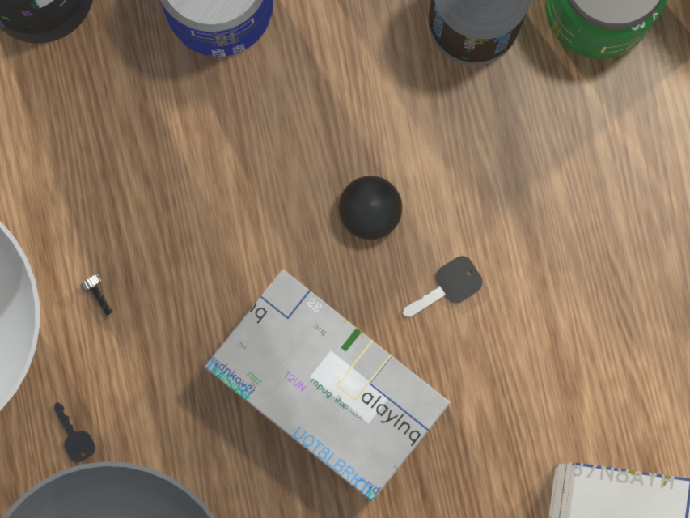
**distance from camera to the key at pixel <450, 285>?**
181 cm

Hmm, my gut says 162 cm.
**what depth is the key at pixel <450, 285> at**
181 cm

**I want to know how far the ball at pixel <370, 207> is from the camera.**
177 cm

